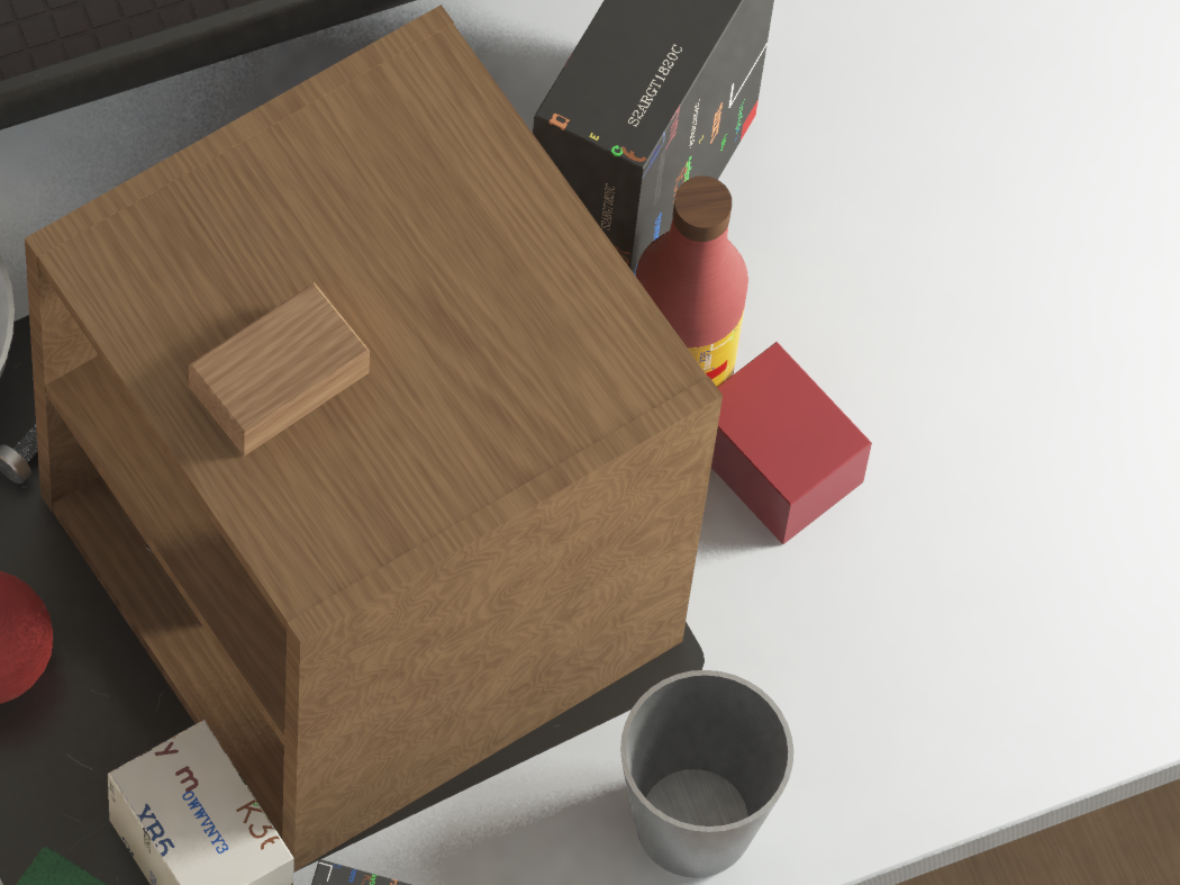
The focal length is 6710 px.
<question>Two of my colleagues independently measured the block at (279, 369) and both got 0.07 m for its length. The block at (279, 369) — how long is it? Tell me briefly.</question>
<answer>The overall length of the block at (279, 369) works out to 0.07 m.</answer>
